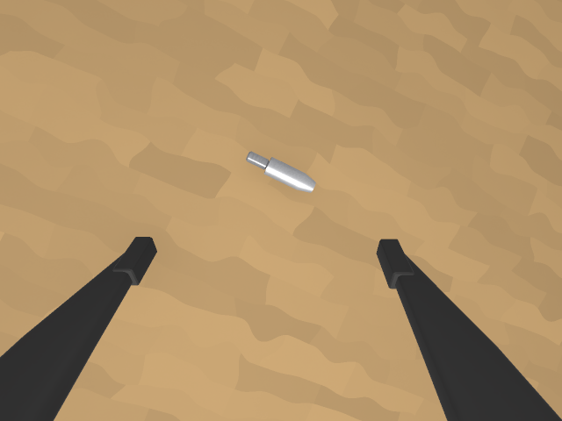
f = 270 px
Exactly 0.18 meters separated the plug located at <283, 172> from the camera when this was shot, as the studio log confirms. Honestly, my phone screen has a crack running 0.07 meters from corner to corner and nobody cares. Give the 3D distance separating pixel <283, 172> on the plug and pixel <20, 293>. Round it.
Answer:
I get 0.18 meters.
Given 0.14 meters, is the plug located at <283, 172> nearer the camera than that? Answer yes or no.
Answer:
no
